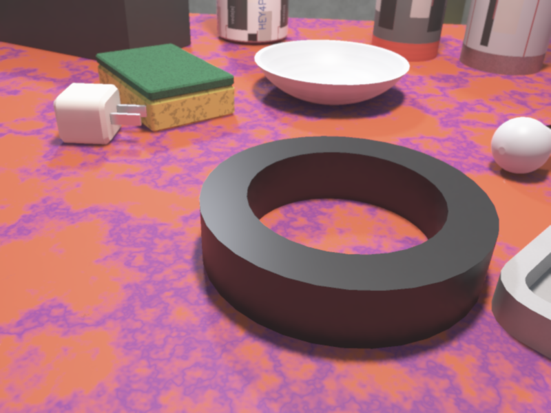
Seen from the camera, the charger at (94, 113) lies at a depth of 28 cm.
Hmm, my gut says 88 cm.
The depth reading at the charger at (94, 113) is 28 cm.
